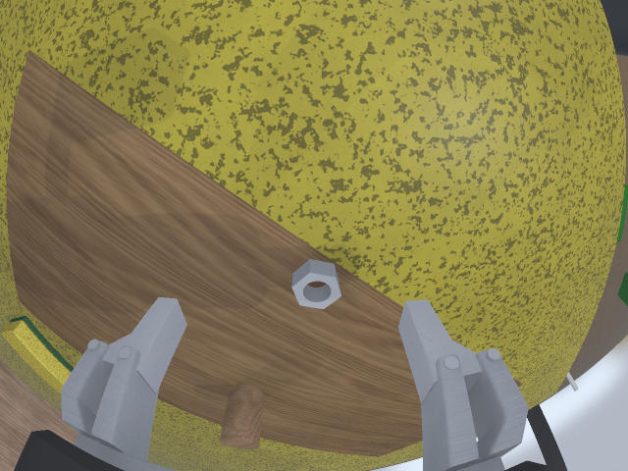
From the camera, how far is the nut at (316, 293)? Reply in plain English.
Measured from the camera, the nut at (316, 293) is 12.2 centimetres away.

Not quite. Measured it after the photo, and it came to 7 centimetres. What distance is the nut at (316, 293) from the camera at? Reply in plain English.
The distance between the lens and the nut at (316, 293) is 7 centimetres.

